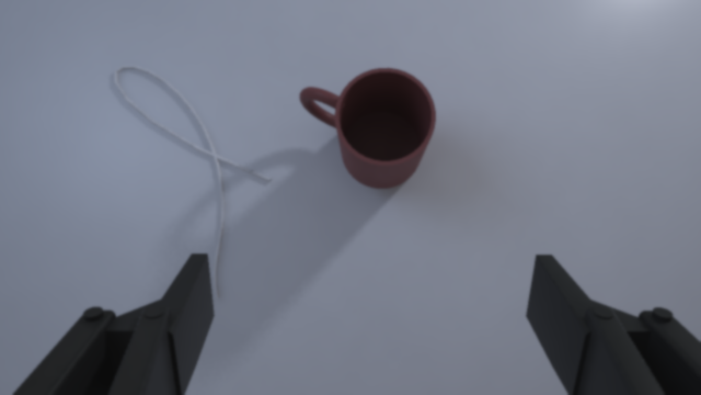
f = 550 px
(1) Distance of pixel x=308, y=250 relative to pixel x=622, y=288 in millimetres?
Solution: 266 millimetres
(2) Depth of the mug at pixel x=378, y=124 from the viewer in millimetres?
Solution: 483 millimetres
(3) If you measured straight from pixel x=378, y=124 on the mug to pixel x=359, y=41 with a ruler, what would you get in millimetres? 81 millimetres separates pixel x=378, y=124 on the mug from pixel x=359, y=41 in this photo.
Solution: 81 millimetres
